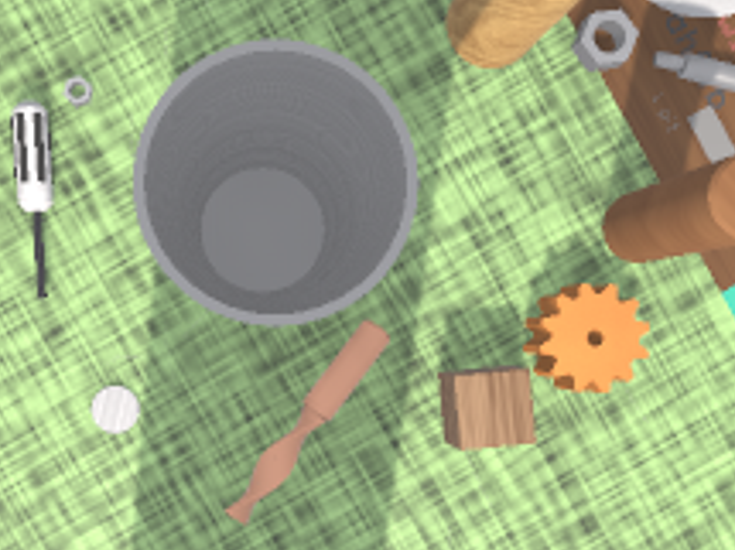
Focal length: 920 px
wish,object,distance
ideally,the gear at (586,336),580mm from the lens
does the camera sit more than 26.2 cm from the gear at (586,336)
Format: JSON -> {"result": true}
